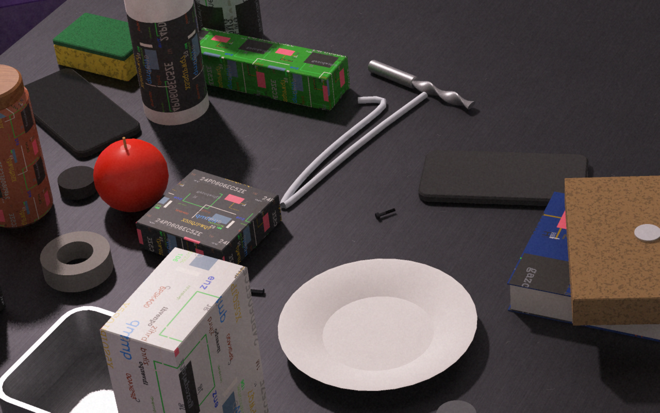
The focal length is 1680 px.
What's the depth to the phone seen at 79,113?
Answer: 65 in
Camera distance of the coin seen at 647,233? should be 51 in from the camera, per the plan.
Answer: 53 in
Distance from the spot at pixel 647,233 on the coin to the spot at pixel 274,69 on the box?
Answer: 18 in
